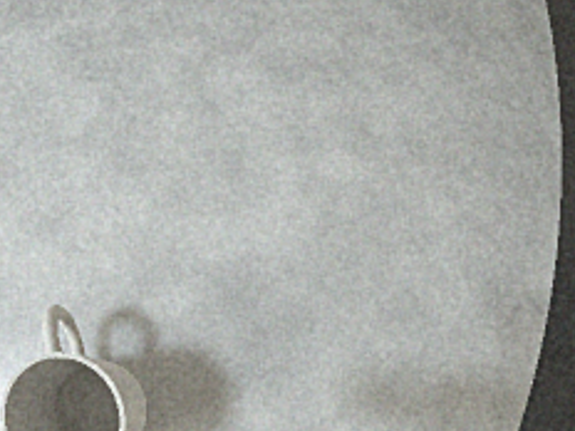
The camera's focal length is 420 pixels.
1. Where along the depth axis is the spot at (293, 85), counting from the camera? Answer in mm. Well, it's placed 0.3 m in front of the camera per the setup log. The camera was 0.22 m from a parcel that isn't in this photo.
300 millimetres
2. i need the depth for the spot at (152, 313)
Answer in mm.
219 millimetres
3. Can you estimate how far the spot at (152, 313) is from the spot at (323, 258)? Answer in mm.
106 millimetres
